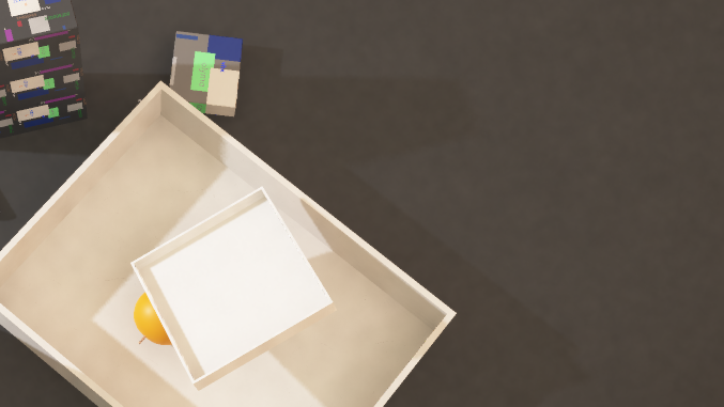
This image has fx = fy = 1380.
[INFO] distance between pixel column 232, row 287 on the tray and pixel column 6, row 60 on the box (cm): 32
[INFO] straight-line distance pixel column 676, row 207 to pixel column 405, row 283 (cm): 35
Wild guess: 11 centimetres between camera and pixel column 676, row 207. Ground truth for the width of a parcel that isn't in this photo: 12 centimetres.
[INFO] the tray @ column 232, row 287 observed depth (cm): 140
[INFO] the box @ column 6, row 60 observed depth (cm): 133
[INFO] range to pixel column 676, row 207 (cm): 160
